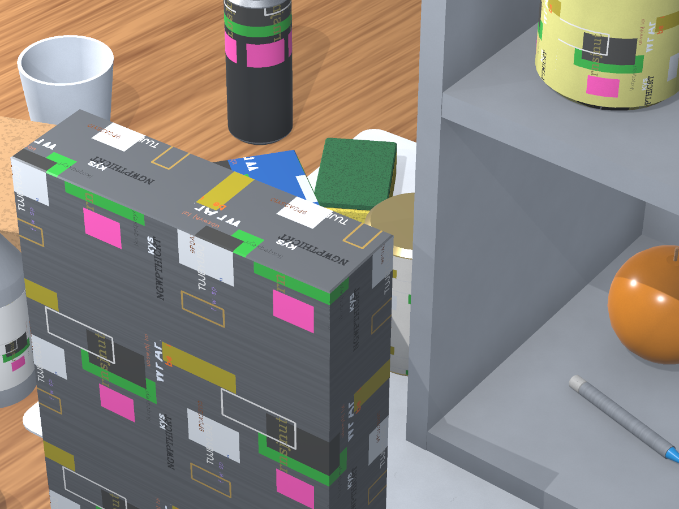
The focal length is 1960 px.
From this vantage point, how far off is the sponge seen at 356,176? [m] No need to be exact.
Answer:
1.5 meters
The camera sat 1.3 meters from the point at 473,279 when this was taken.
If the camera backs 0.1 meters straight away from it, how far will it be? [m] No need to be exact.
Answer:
1.4 meters
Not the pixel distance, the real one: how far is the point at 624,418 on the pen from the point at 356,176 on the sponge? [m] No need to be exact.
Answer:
0.3 meters
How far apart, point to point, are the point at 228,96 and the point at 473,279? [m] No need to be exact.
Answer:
0.4 meters
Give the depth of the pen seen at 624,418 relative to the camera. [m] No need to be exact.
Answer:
1.3 meters
